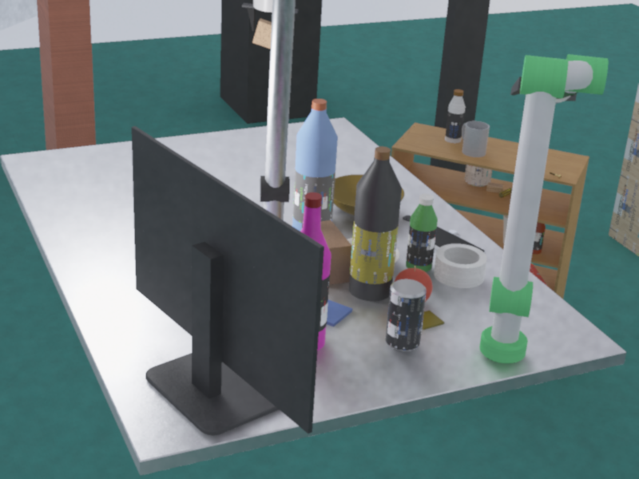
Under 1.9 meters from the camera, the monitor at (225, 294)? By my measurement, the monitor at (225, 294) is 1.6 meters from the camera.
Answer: Yes.
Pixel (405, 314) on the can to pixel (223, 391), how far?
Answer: 0.33 meters.
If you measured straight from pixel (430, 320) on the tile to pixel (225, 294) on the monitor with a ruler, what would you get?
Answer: 0.47 meters.
